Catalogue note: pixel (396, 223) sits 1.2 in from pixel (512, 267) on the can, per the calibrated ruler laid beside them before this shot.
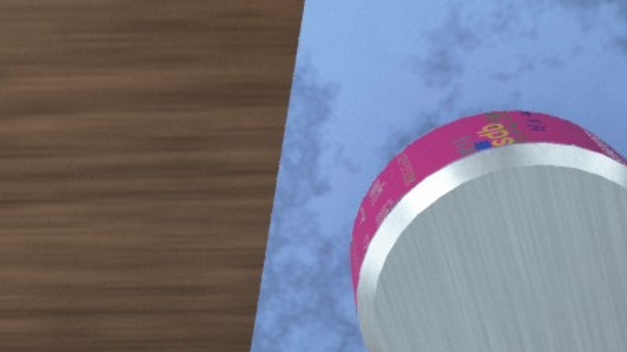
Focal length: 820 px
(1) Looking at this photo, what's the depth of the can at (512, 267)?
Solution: 7.9 in.
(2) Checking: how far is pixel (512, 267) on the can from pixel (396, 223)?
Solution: 1.2 in.
